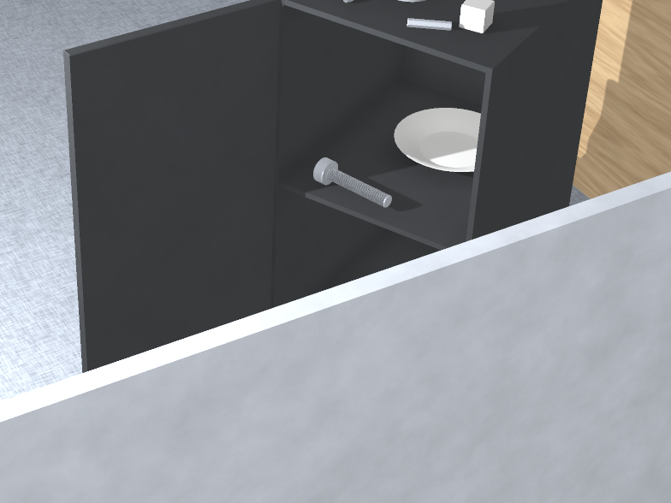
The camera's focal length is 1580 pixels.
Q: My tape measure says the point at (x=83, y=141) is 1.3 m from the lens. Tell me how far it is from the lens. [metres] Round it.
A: 1.3 m
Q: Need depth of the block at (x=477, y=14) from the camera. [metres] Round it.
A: 1.3 m
